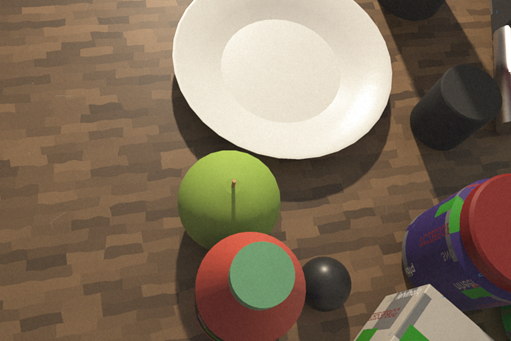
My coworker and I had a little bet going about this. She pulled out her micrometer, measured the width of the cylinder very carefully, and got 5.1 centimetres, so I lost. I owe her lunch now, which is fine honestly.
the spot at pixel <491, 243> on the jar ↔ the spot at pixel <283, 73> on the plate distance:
22.8 centimetres
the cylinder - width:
5.1 centimetres
